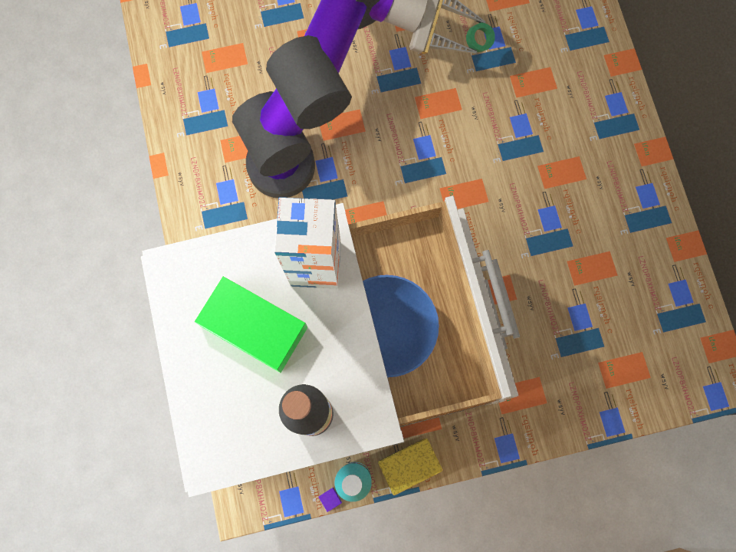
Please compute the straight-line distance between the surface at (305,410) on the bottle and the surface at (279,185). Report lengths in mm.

Straight line: 707 mm.

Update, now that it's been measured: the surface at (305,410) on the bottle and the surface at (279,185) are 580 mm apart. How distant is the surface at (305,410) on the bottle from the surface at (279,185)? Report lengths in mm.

According to the information above, 580 mm.

